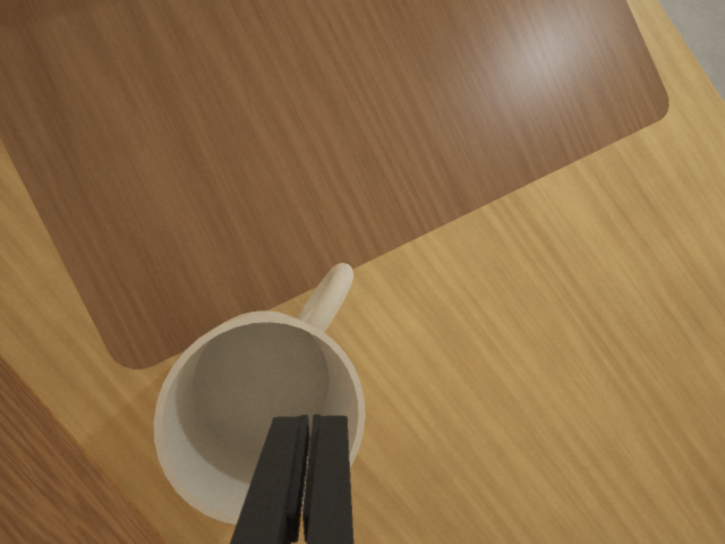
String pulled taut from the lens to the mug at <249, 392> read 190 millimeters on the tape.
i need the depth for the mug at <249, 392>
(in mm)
The z-distance from the camera to the mug at <249, 392> is 190 millimeters.
